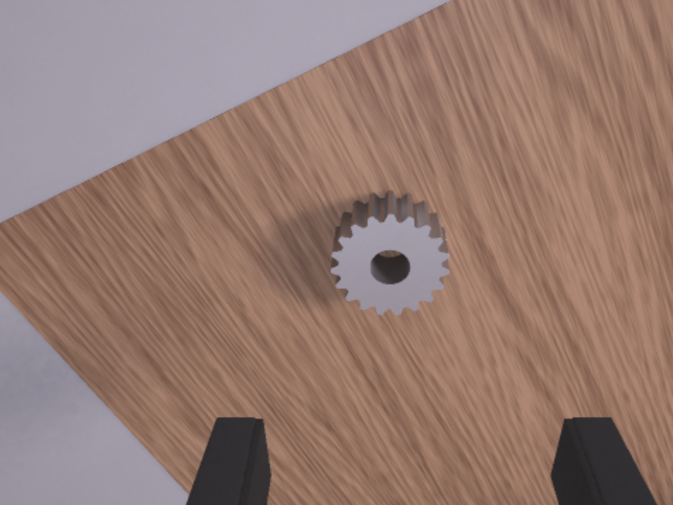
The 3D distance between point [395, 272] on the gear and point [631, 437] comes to 14.1 cm.
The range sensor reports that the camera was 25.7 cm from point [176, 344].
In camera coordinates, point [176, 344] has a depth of 25.7 cm.
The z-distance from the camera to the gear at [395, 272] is 21.9 cm.
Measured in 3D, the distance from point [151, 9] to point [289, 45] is 4.3 cm.
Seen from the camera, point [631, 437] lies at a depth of 26.7 cm.
